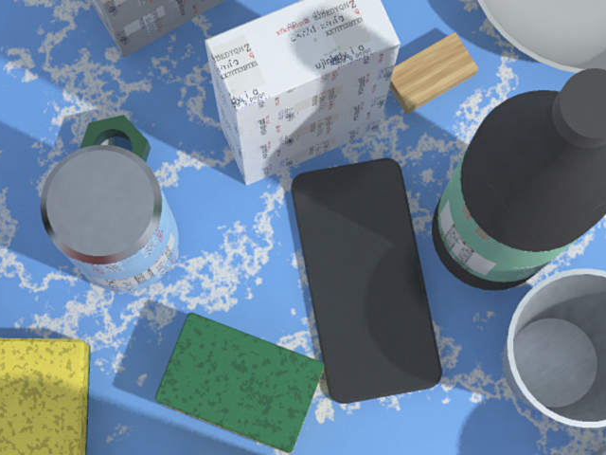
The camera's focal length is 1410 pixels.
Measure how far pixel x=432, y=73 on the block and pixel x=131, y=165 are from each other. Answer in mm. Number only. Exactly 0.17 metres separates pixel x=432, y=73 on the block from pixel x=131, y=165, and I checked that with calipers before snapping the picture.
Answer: 170
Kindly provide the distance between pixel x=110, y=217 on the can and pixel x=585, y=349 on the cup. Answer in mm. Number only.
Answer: 237
